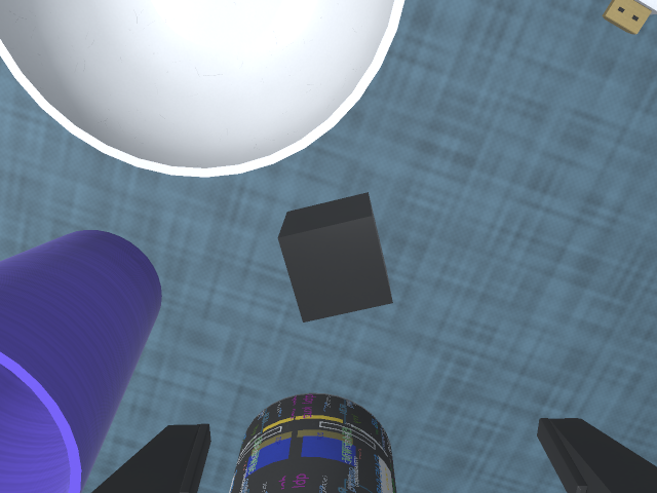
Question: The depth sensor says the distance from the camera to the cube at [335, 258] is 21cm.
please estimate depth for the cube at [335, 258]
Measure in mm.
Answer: 210

